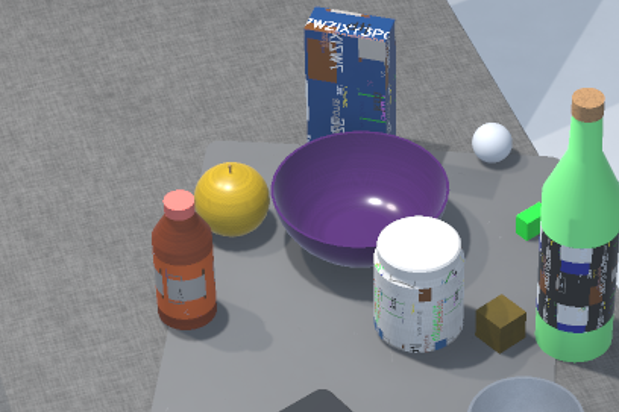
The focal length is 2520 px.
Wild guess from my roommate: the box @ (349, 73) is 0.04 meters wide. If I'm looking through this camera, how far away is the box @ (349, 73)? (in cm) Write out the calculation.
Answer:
True span: about 9.5 cm
Endpoints: (305, 74), (395, 74)
Apparent span = 395 - 305 = 90 px
Distance = focal length * true span / apparent span = 2520 * 9.5 / 90 = 266.0 cm
